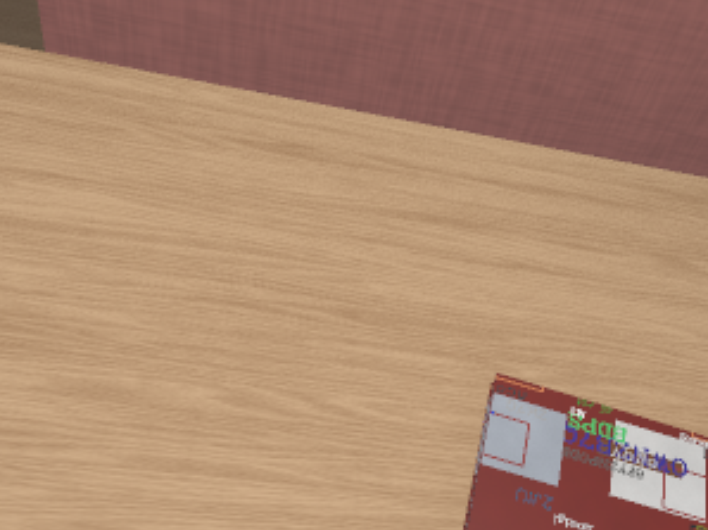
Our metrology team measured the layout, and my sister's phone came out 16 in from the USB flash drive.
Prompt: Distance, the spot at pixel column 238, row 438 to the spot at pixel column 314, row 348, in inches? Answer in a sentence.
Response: The 3D distance between the spot at pixel column 238, row 438 and the spot at pixel column 314, row 348 comes to 3 in.

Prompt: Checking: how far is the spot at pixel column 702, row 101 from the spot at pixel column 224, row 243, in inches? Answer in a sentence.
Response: The straight-line distance between the spot at pixel column 702, row 101 and the spot at pixel column 224, row 243 is 19.4 in.

